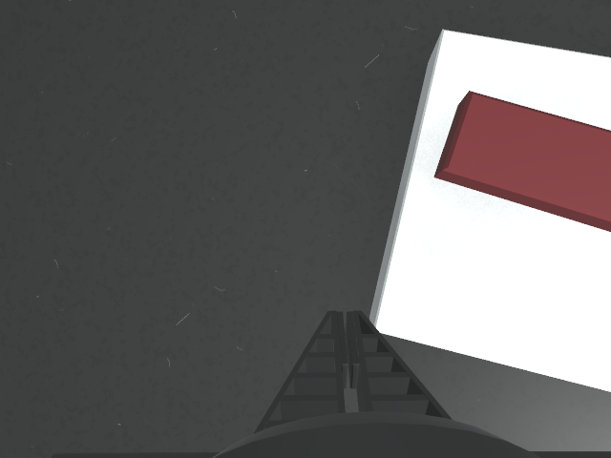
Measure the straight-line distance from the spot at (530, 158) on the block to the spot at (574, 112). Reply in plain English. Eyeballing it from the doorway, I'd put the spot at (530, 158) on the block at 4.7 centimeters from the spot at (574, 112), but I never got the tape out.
The Euclidean distance from the spot at (530, 158) on the block to the spot at (574, 112) measures 3.9 centimeters.
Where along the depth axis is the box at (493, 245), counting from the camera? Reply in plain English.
The box at (493, 245) is at a depth of 16.6 centimeters.
